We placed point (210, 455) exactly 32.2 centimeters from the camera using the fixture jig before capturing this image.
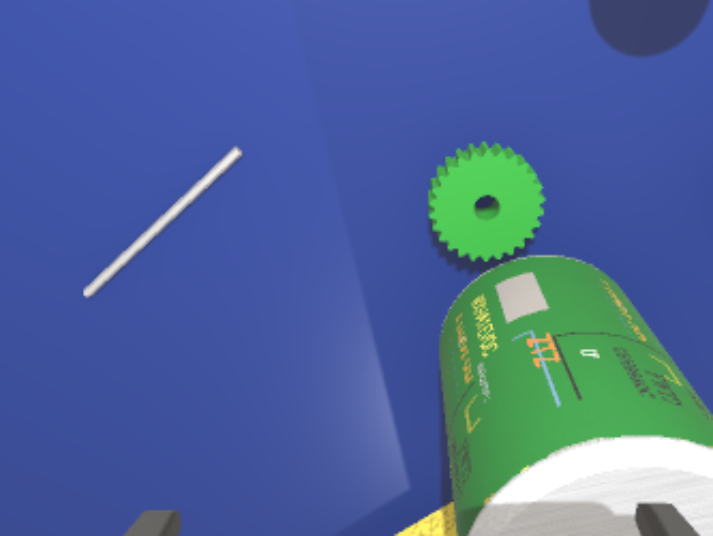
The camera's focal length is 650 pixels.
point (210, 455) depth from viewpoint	32.2 centimeters.
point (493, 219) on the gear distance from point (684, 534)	14.6 centimeters.
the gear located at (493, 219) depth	25 centimeters.
